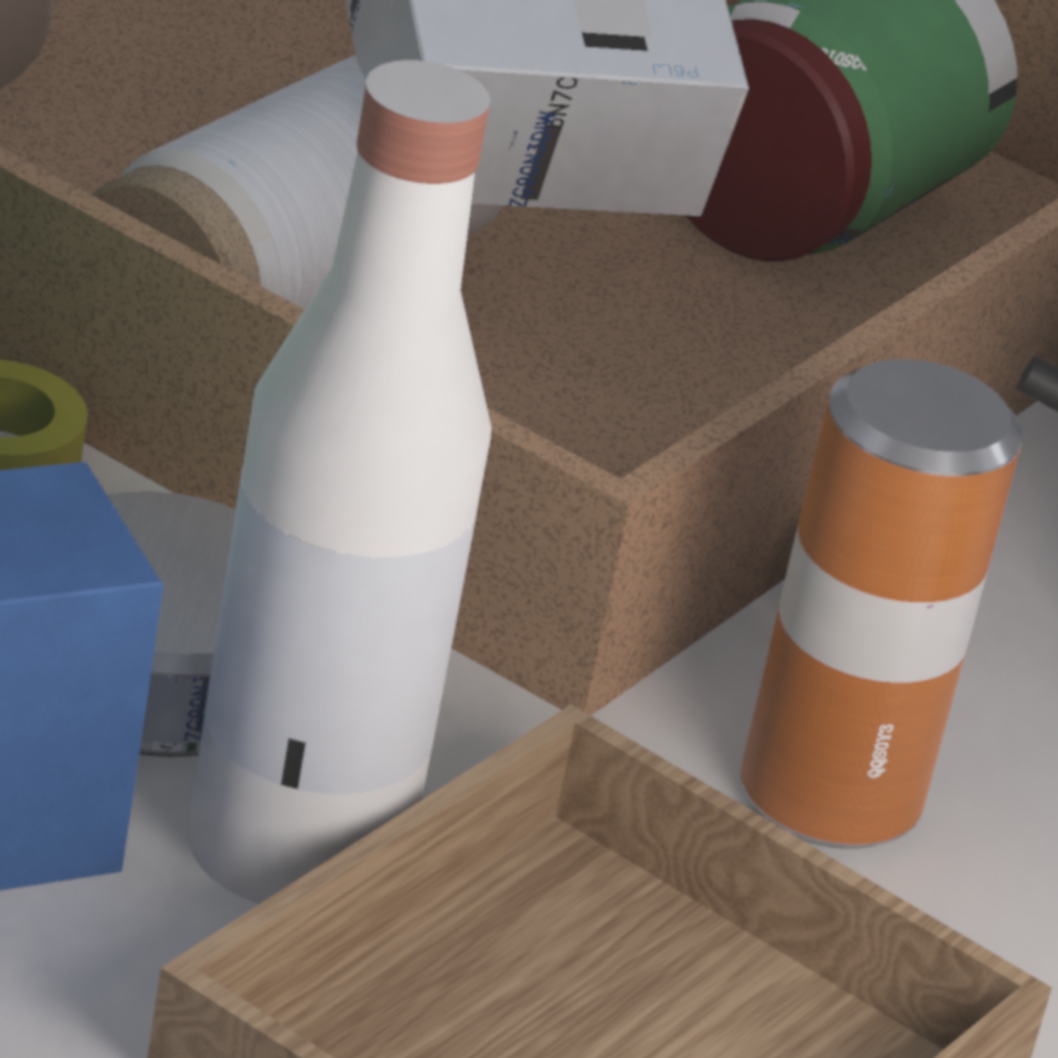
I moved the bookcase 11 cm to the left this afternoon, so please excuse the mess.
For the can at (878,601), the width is 5.2 cm.
